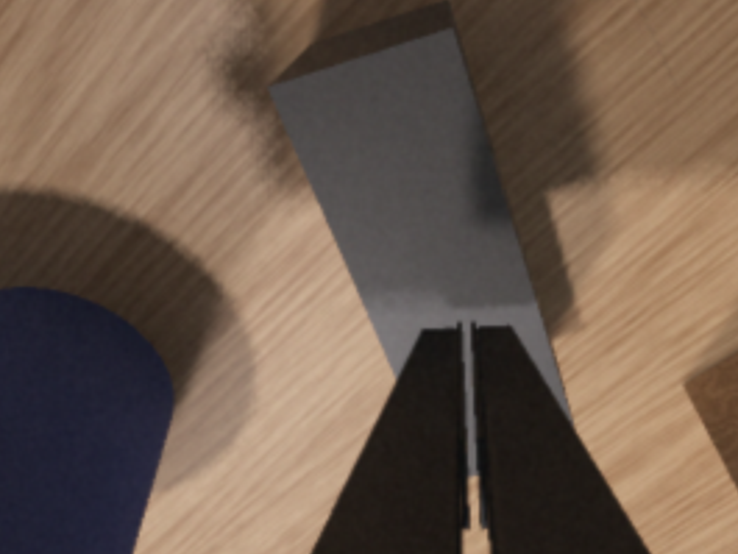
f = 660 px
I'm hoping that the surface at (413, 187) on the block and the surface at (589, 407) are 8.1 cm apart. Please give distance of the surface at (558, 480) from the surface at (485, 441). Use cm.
1 centimeter
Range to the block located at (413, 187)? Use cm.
10.7 centimeters
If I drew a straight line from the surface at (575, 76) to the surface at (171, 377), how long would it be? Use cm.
12.4 centimeters
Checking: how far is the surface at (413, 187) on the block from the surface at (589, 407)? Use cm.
9.8 centimeters
